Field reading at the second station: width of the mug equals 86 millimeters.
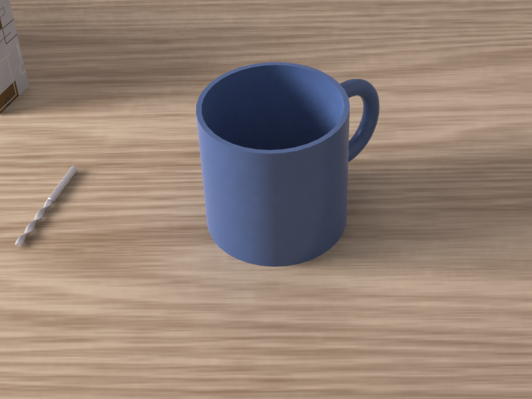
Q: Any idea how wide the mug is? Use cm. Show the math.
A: Physical size = 8.6 cm (given)
No estimate is needed, so the answer is 8.6 cm.
